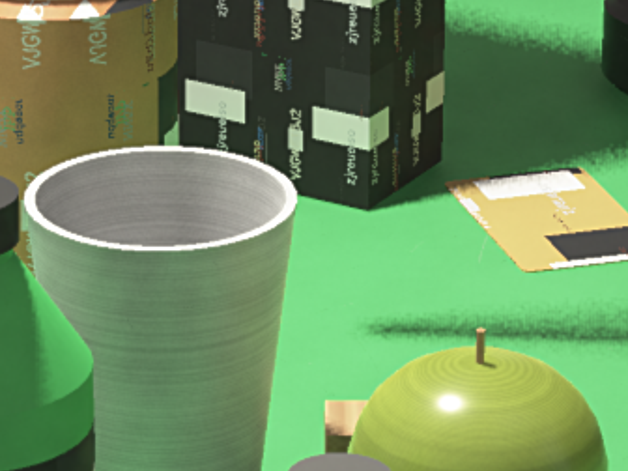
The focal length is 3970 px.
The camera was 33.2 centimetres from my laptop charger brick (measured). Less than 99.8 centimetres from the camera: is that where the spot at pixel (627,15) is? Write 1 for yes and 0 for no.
0
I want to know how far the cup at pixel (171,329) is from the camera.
Its depth is about 114.9 centimetres.
